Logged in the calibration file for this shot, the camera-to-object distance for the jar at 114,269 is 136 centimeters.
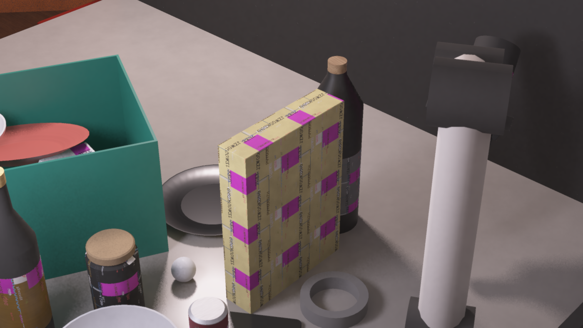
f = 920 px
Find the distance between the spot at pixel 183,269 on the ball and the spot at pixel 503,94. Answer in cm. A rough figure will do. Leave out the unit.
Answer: 66
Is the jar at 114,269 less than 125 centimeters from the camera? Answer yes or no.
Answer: No.
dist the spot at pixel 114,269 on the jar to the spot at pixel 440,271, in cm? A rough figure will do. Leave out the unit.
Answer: 49
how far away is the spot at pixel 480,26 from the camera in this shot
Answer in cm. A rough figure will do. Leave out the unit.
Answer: 168
